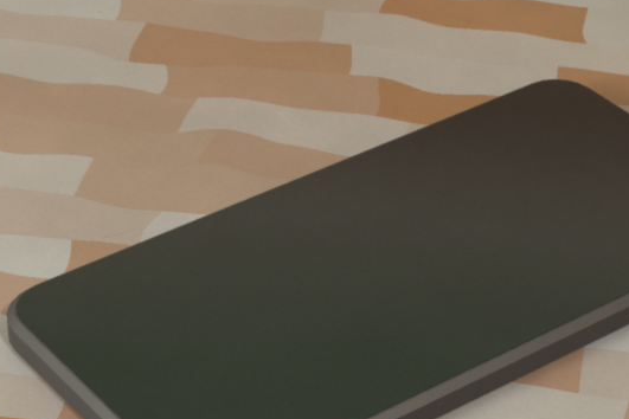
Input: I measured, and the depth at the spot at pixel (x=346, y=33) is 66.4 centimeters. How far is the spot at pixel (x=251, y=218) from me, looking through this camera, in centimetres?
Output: 56.6 centimeters
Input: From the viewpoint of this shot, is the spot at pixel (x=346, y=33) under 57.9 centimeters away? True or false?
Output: false
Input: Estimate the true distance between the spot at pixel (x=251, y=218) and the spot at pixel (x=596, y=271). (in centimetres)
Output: 9 centimeters
